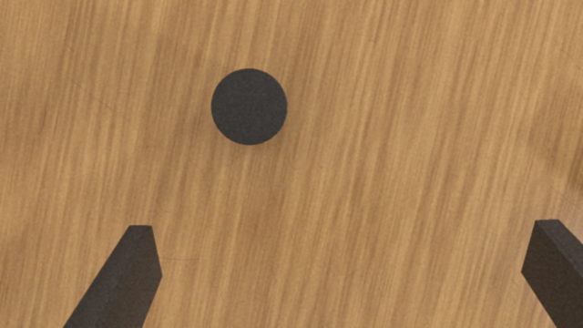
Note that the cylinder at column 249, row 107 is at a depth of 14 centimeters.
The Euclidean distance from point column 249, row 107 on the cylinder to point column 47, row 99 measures 10.2 centimeters.
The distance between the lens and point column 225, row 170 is 19.1 centimeters.
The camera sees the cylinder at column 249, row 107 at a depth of 14 centimeters.
